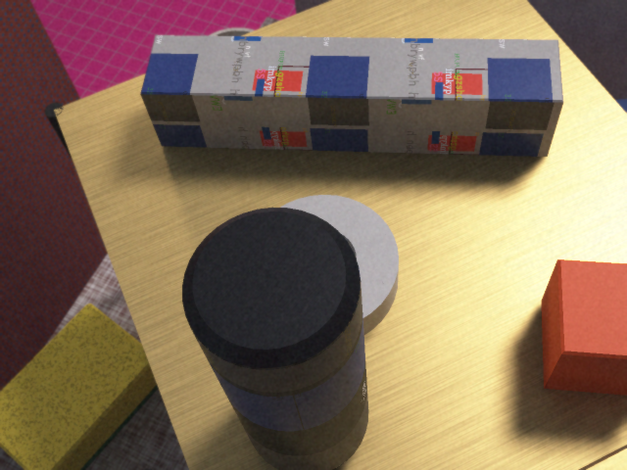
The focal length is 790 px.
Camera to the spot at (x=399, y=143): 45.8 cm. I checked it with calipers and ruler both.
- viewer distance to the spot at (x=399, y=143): 45.8 cm.
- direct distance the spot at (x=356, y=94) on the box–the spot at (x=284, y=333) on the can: 20.9 cm.
